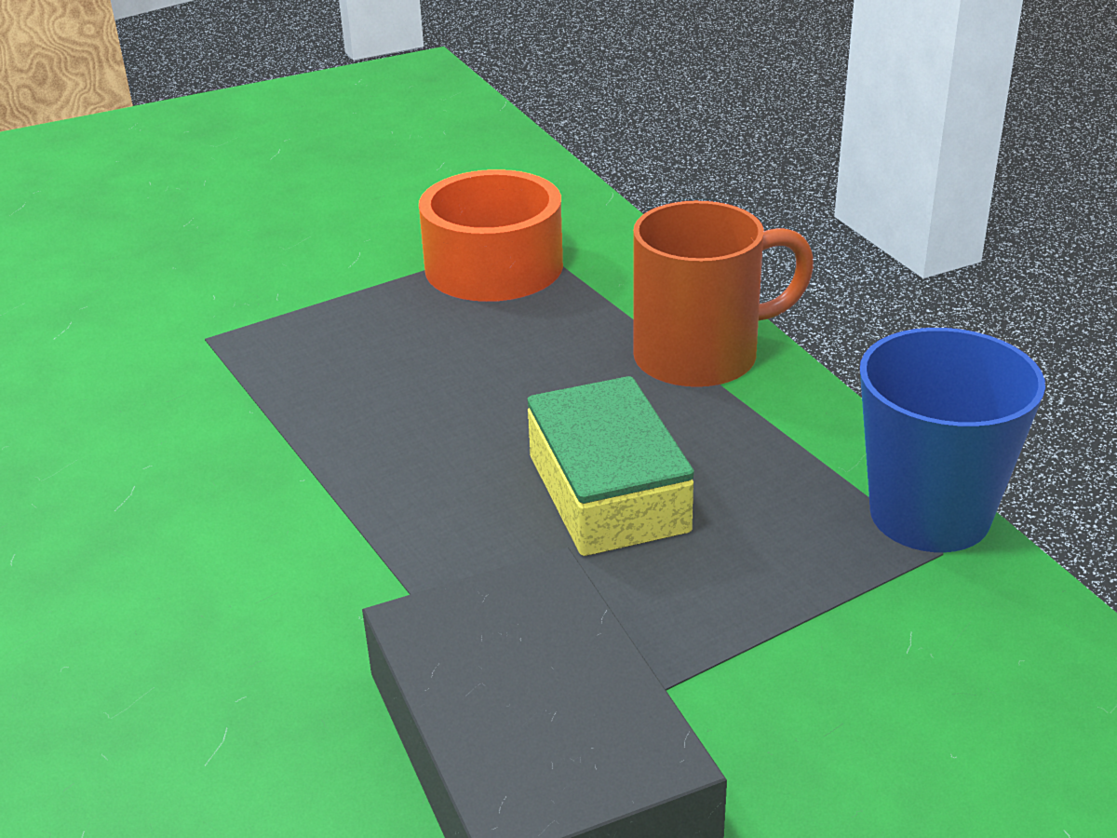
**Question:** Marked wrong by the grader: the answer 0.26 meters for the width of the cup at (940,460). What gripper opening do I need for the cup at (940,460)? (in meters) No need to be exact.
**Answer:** 0.07

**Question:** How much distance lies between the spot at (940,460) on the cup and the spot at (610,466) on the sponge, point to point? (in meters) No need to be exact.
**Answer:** 0.15

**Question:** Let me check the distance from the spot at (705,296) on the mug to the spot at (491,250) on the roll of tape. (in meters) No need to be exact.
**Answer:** 0.16

